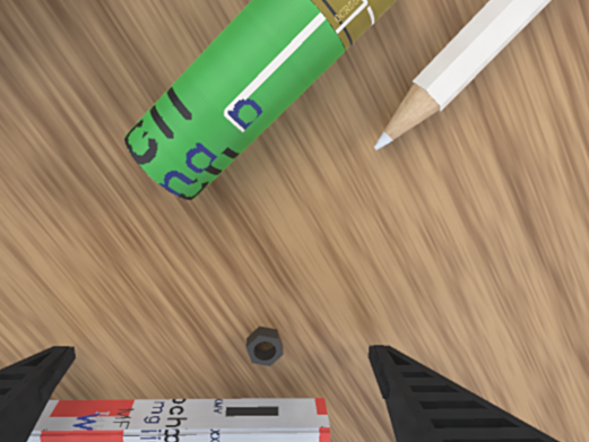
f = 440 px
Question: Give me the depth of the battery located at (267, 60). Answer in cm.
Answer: around 8.6 cm

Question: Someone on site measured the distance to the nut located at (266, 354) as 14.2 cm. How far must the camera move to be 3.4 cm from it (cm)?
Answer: 10.8 cm

